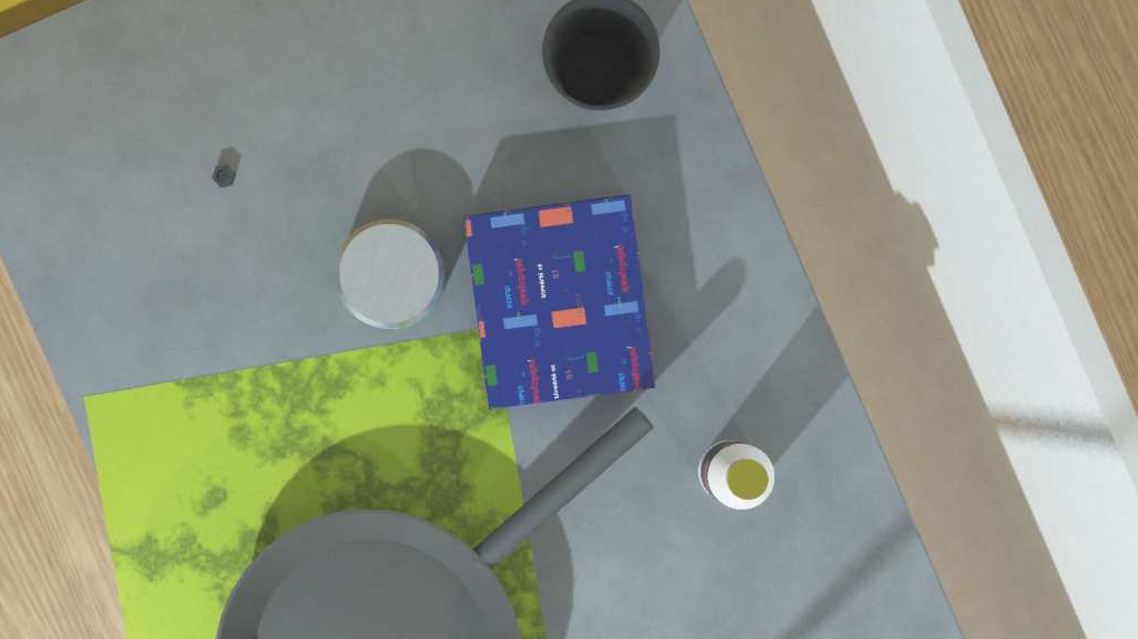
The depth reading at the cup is 1.62 meters.
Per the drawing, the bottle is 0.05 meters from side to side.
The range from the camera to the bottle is 1.59 meters.
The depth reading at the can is 1.68 meters.
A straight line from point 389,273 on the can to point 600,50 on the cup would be 0.26 meters long.
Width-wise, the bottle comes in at 0.05 meters.
